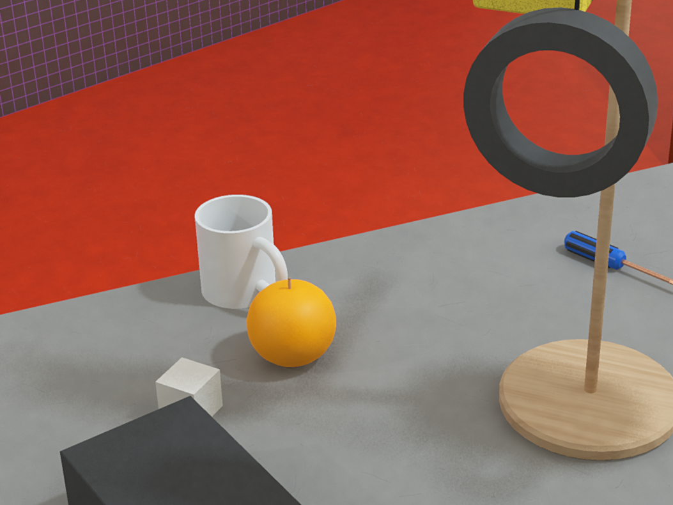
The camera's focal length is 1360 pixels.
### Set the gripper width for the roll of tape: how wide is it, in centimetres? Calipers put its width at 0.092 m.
9.2 centimeters

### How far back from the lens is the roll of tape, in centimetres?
The depth is 64.1 centimeters.

